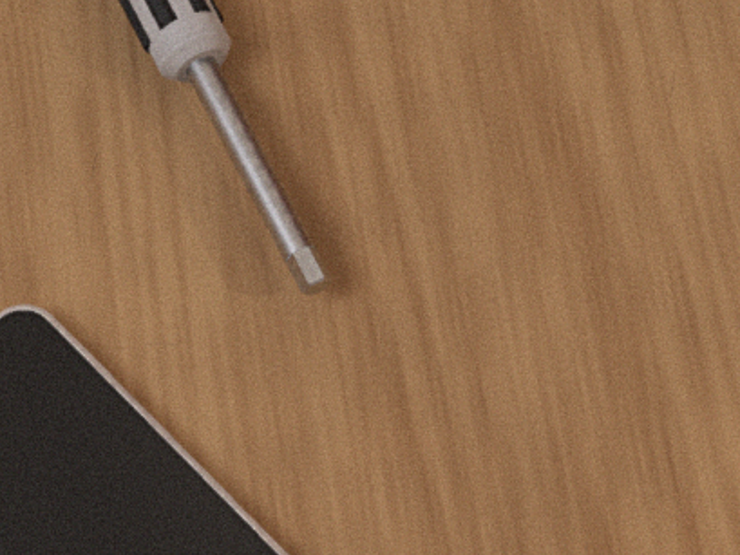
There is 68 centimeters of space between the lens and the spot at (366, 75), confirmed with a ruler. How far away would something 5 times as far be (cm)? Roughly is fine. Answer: That would be 340 centimeters.
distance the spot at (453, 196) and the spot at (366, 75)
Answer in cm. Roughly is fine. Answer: It comes to 4 centimeters.
